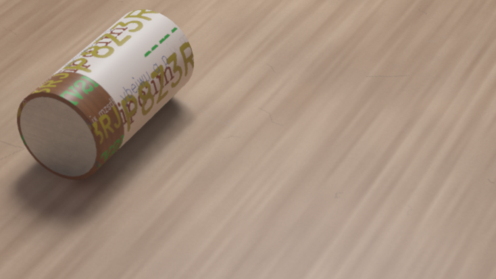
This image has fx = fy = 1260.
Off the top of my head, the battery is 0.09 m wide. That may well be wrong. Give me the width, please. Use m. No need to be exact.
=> 0.03 m
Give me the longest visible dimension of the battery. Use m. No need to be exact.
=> 0.07 m
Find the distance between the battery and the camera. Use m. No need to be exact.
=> 0.4 m
